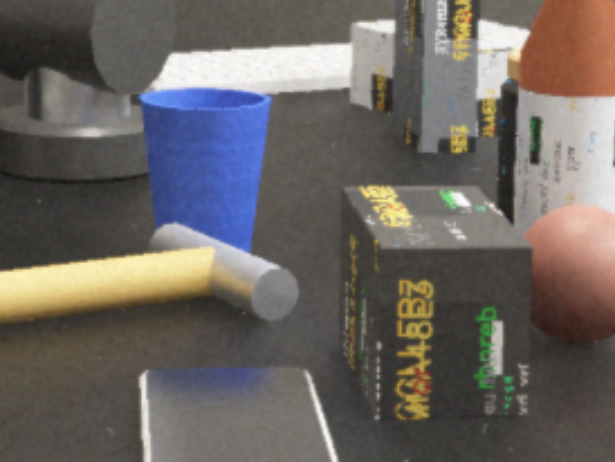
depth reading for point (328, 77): 178 cm
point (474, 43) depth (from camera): 152.6 cm
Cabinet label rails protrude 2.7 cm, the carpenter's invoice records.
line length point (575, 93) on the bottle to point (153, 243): 24.1 cm
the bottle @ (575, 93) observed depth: 110.5 cm
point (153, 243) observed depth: 118.8 cm
